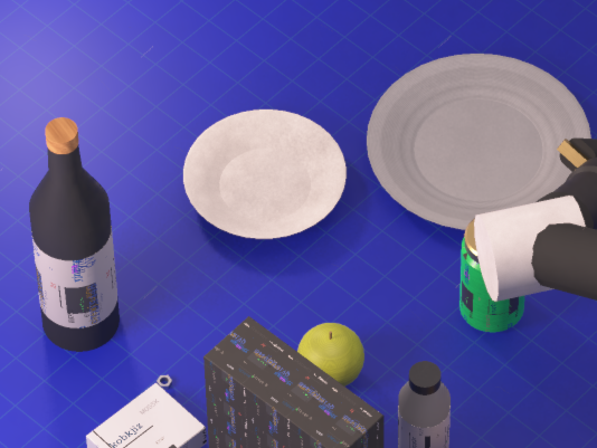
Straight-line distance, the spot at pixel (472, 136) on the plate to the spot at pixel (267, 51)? 0.8 feet.
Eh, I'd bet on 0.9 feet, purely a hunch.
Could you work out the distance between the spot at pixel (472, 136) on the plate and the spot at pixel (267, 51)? 0.8 feet.
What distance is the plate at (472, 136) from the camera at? 13 feet.
